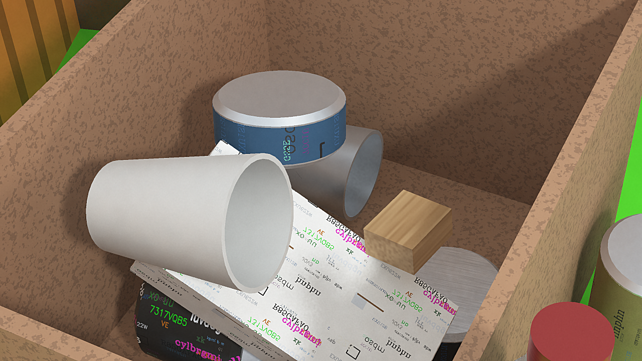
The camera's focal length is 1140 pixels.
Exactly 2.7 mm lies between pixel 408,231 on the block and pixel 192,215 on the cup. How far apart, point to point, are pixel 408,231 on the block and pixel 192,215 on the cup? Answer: That 2.7 mm doesn't fit this picture. I'd estimate 156 mm.
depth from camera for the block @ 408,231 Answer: 688 mm
